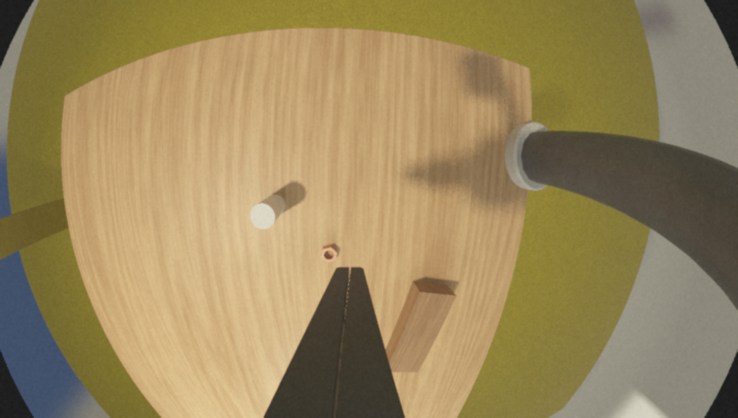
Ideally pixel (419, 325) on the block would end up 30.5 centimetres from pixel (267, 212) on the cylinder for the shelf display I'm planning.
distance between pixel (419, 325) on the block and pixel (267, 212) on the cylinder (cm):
21.9
